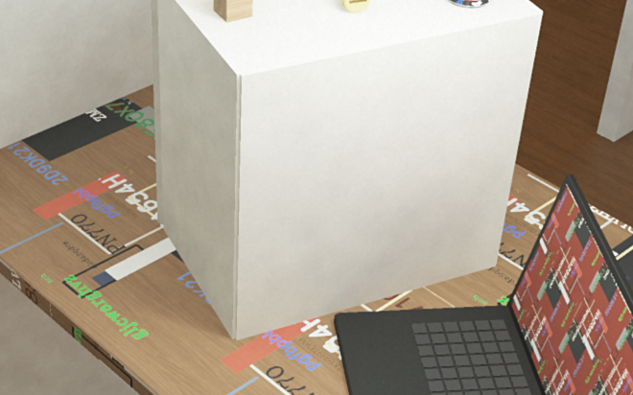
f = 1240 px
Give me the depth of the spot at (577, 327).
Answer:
1.32 meters
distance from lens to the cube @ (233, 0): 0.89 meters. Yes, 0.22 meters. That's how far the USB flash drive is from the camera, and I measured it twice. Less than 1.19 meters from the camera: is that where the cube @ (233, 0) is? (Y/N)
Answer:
Y
